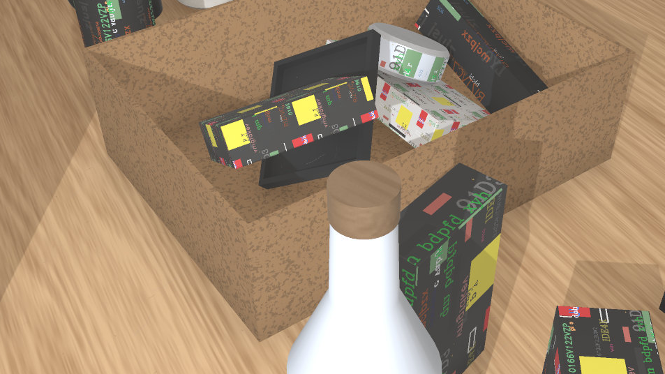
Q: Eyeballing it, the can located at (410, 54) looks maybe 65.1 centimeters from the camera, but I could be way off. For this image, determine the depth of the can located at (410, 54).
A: ~80.8 centimeters
